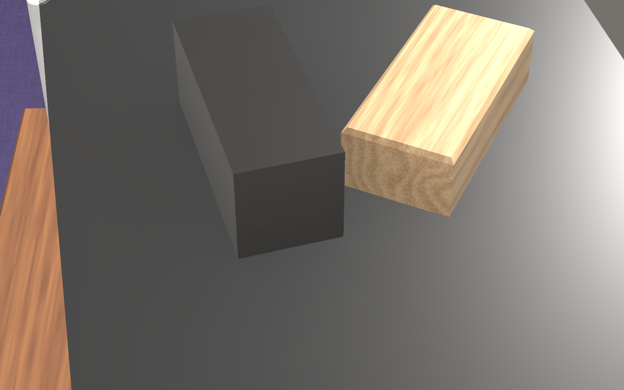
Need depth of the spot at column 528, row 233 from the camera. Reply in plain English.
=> Roughly 0.367 m from the viewpoint.
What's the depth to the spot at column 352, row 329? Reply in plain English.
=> Around 0.339 m.
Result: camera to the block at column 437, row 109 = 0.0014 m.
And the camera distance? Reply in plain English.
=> It looks closer to 0.373 m, so I'd double-check that 0.0014 m.
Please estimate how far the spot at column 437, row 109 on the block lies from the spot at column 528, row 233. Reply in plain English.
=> 0.045 m
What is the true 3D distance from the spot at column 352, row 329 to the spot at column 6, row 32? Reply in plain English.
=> It's about 1.892 m.
